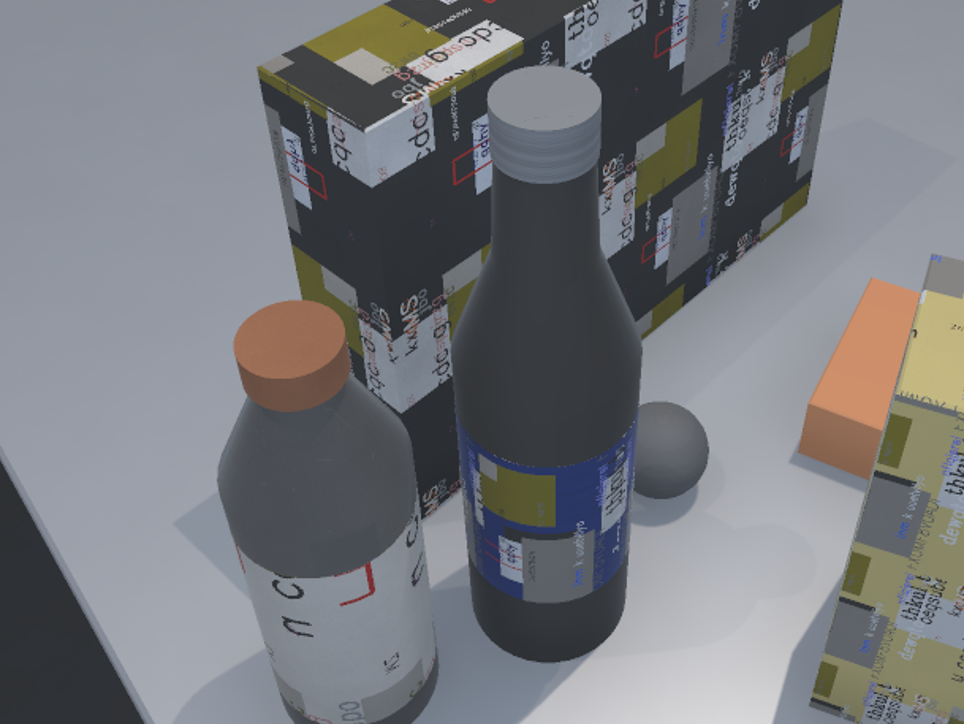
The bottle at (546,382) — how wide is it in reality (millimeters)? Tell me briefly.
Close to 57 mm.
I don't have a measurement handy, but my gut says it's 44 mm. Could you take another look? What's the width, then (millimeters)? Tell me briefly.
Close to 57 mm.
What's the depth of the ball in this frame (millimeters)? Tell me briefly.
The ball sits about 477 mm away.
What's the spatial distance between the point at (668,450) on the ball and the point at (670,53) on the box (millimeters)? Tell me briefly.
Estimated: 156 mm.
